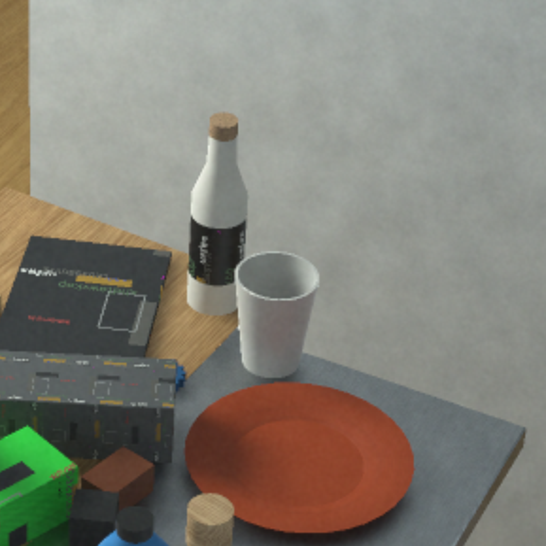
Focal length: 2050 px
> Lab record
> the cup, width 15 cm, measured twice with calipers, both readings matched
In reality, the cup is 15 cm wide.
